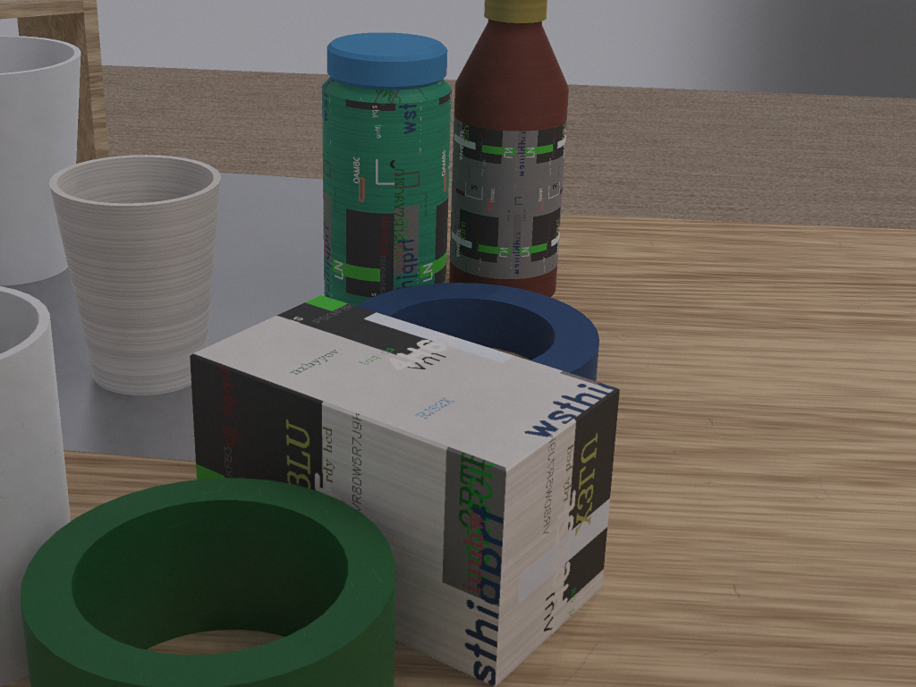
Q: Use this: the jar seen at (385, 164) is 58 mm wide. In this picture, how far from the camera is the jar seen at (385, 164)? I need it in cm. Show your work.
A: Physical size: about 5.8 cm (given)
Endpoints: (323, 169), (448, 169)
Apparent size = 448 - 323 = 125 px
Focal length: about 1360 px
Distance = focal length * physical size / apparent size = 1360 * 5.8 / 125 = 63.1 cm
